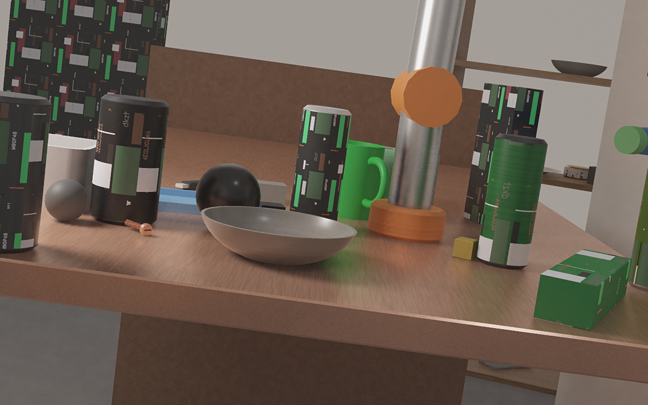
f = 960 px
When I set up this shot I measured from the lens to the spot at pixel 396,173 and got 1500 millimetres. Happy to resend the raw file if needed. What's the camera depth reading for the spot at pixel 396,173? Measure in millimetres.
1500 millimetres

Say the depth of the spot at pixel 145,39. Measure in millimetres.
approximately 4732 millimetres

